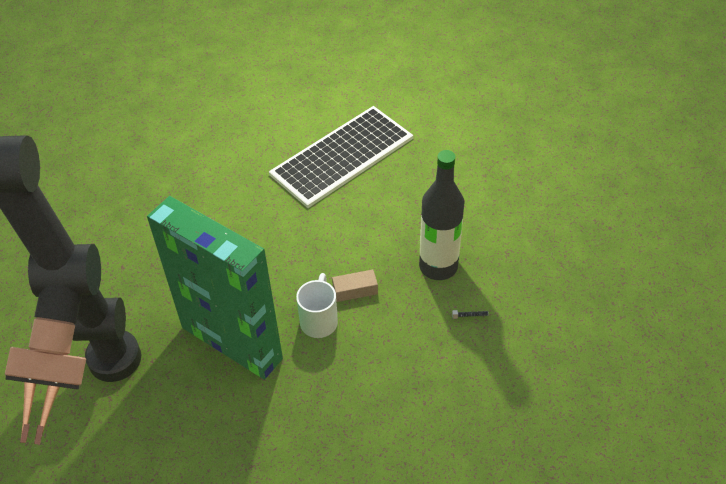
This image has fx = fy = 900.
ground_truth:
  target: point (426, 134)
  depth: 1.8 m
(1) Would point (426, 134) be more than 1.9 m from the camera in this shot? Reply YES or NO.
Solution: NO
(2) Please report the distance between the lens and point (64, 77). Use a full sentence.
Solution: The distance from the camera to point (64, 77) is 1.9 m.
